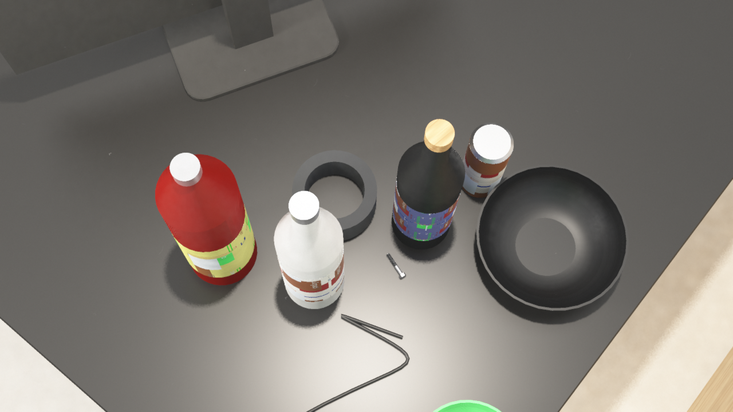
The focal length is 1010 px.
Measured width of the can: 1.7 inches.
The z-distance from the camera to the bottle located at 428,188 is 36.6 inches.
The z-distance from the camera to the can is 39.7 inches.
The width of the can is 1.7 inches.
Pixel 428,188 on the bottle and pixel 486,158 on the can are 4.1 inches apart.
